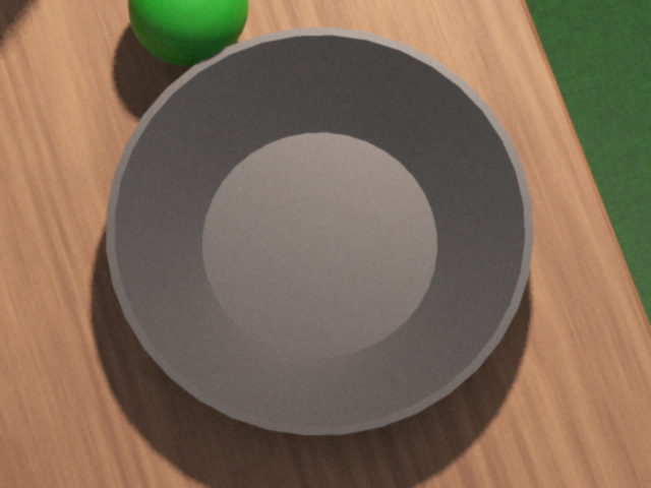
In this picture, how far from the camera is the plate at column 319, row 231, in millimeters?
1009
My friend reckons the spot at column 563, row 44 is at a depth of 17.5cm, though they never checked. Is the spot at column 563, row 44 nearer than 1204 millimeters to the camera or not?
no
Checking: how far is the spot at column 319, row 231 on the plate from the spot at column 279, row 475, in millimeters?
88
